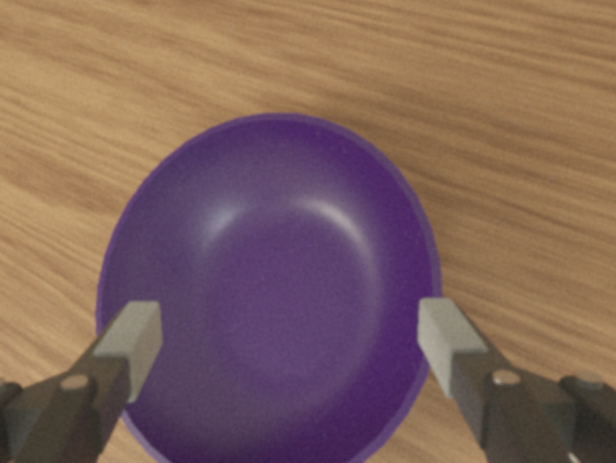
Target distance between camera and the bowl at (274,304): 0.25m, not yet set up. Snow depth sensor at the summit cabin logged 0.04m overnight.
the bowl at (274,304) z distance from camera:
0.23m
